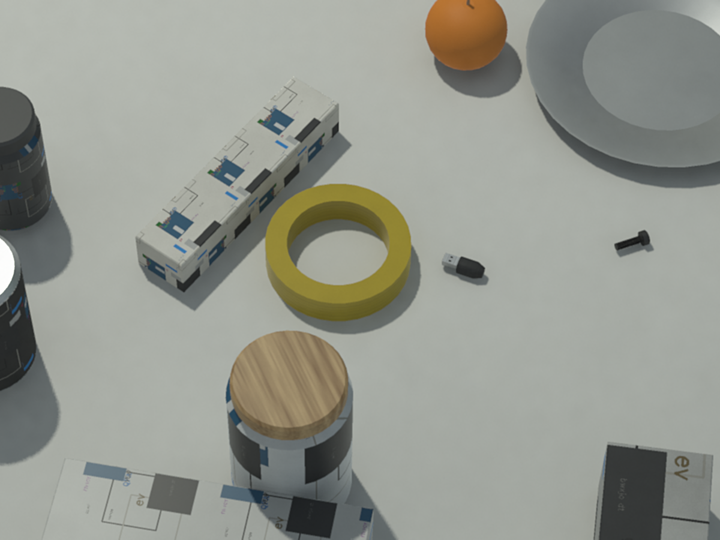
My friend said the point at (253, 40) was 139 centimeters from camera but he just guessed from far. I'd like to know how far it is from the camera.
180 centimeters
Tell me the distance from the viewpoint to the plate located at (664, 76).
178 centimeters
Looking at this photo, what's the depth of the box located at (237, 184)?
168 centimeters
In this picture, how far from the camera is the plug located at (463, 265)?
167 centimeters
